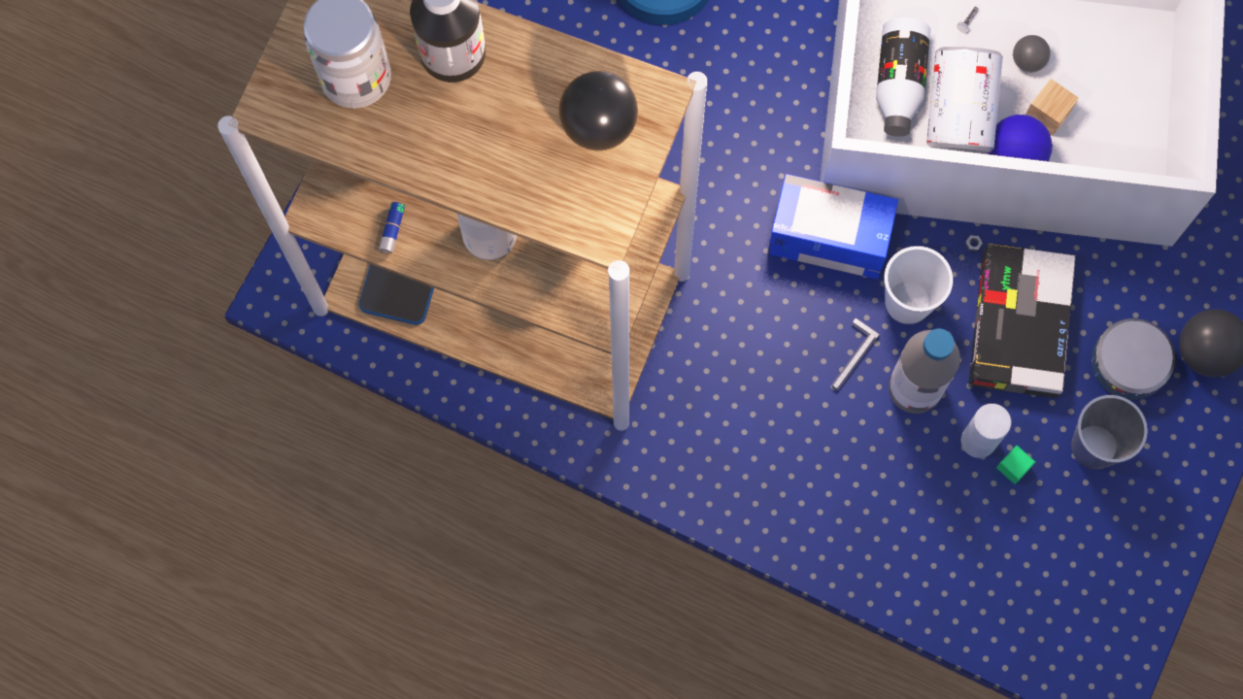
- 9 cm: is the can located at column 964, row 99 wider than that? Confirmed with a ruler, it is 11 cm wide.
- yes
